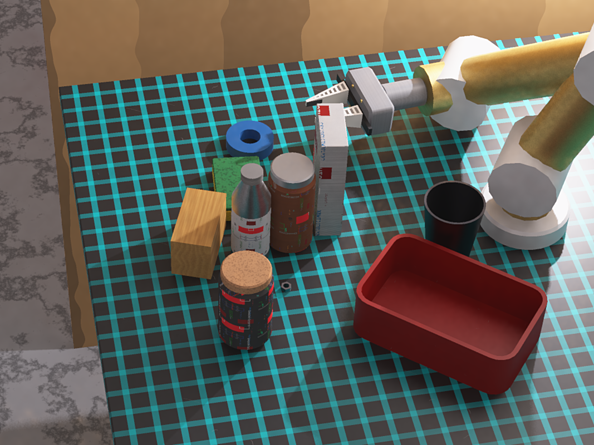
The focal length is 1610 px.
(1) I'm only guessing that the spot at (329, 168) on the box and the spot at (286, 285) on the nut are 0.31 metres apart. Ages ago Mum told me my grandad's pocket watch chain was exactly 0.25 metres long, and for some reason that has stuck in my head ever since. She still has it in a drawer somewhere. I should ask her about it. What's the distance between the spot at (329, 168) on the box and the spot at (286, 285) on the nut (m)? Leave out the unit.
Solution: 0.17
